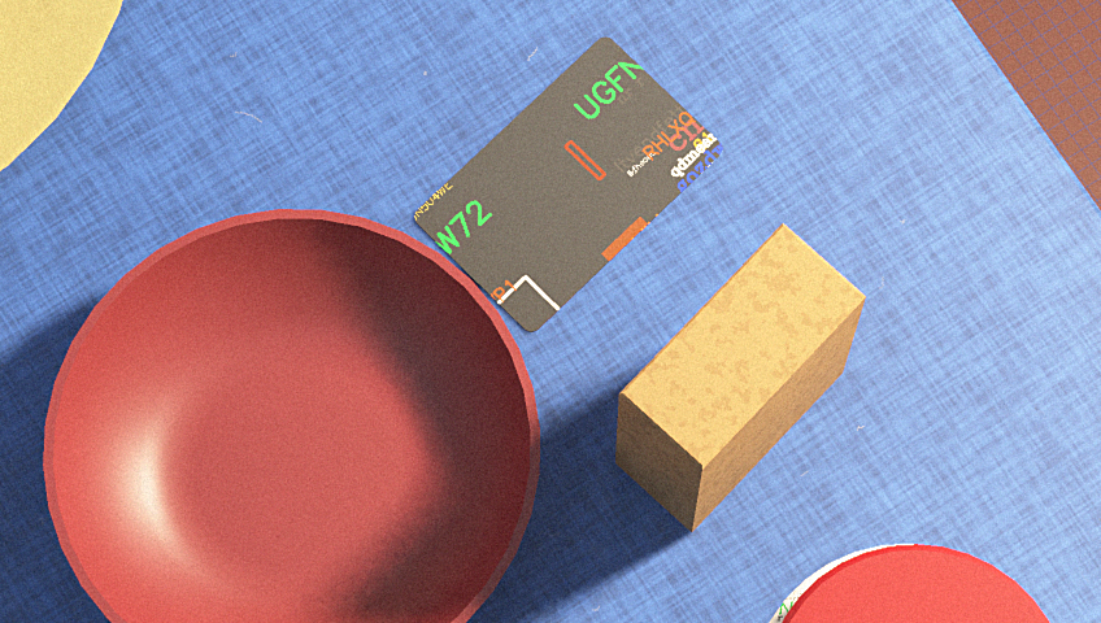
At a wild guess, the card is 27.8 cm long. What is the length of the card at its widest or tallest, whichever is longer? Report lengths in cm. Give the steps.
Distance ≈ 116.3 cm
Opposite edges: (471, 276), (665, 90)
Size in the image = sqrt((665 - 471)^2 + (276 - 90)^2) = 269 px
Focal length ≈ 3710 px
Real size = distance * size in the image / focal length = 116.3 * 269 / 3710 = 8.4 cm
